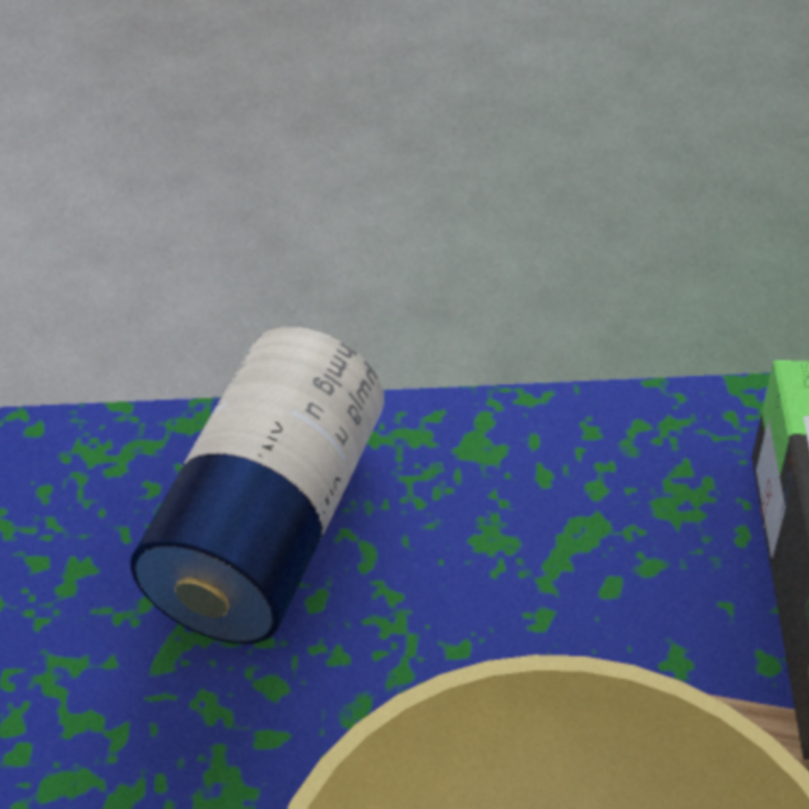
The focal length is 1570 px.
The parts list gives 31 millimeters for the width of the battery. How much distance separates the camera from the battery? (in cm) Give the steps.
Physical size = 3.1 cm (given)
Endpoints: (195, 446), (328, 521)
Apparent size = sqrt((328 - 195)^2 + (521 - 446)^2) = 153 px
Depth = focal length * physical size / apparent size = 1570 * 3.1 / 153 = 31.8 cm
